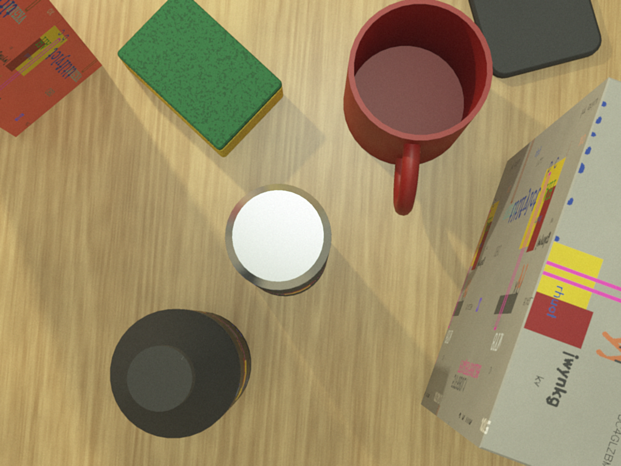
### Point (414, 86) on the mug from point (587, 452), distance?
It's about 11.8 inches.

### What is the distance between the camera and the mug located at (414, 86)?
Close to 25.5 inches.

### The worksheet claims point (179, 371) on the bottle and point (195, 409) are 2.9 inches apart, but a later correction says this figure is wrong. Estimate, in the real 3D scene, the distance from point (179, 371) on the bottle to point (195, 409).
1.4 inches

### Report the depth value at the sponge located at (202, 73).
24.3 inches from the camera.

